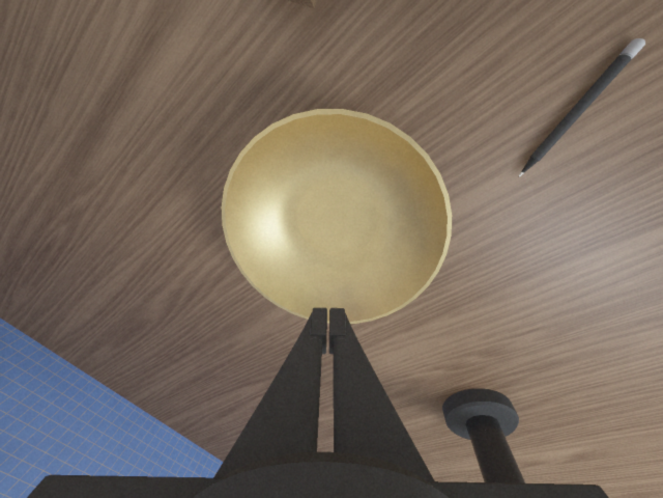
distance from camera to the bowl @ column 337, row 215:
232 mm
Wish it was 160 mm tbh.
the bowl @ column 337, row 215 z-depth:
232 mm
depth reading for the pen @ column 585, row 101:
168 mm
